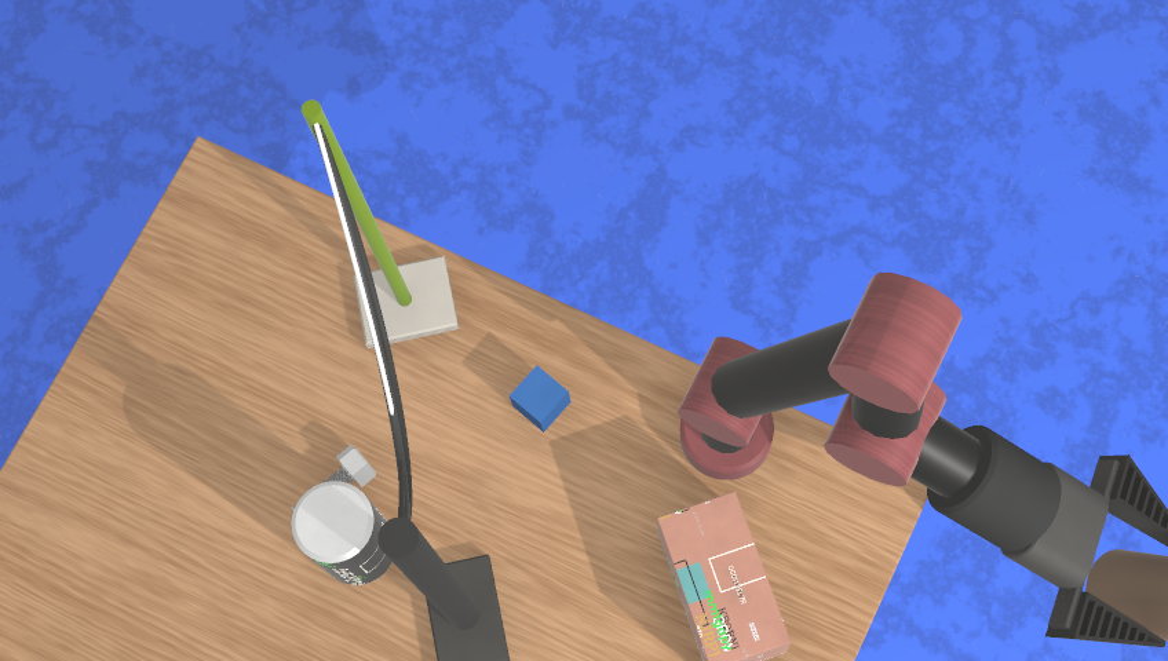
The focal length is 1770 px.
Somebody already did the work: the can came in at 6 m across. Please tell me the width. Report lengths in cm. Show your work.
6 m can't be right, so I'll go by the picture.
Depth ≈ 140.0 cm
Endpoints: (316, 561), (372, 505)
Size in the image = √((372 - 316)² + (561 - 505)²) = 79 px
Physical size = depth · size in the image / focal length = 140.0 · 79 / 1770 = 6.2 cm
